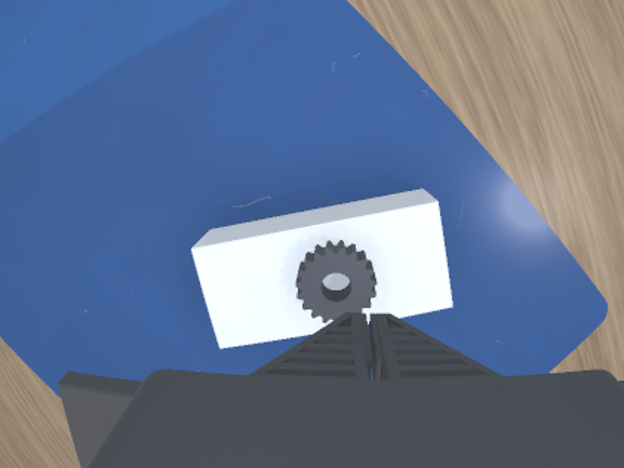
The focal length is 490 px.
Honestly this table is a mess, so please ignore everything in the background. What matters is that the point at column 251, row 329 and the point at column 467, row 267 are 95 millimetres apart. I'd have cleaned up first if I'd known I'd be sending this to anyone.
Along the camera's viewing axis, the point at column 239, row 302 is 179 millimetres out.
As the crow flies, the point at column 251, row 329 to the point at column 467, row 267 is 95 millimetres.
